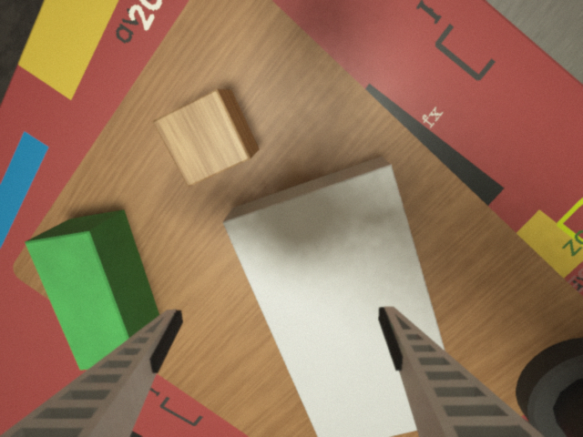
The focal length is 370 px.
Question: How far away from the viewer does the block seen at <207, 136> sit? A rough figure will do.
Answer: approximately 0.2 meters

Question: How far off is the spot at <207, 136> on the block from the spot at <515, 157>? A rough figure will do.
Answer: approximately 0.19 meters

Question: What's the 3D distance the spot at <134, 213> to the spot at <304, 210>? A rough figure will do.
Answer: approximately 0.13 meters

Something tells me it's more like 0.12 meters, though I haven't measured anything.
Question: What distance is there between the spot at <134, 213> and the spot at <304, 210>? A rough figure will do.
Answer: approximately 0.13 meters

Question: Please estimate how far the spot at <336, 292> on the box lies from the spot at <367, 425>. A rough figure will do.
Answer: approximately 0.11 meters

